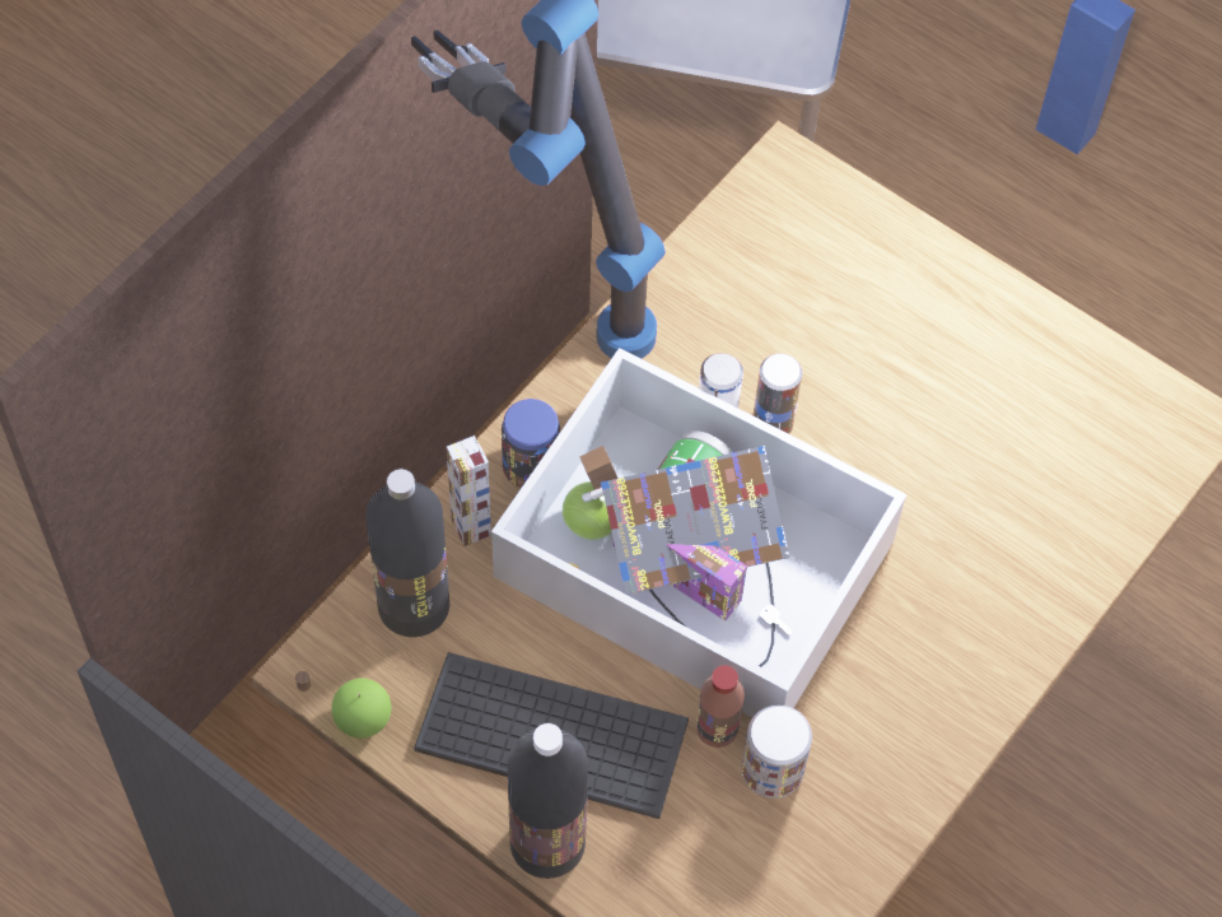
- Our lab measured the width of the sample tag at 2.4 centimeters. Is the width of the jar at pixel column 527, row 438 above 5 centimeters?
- Yes
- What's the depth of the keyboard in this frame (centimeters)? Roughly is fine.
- 292 centimeters
